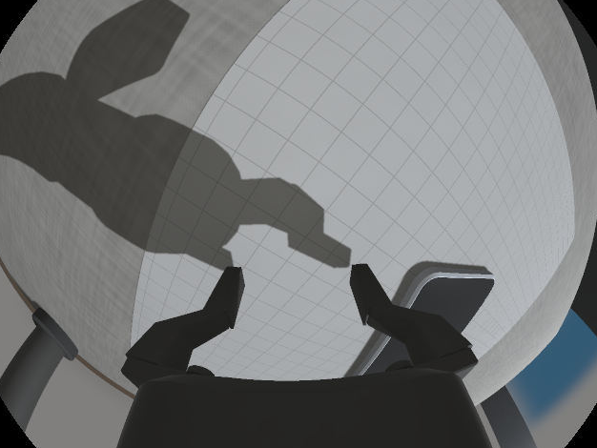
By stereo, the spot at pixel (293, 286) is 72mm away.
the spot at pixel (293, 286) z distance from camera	72mm
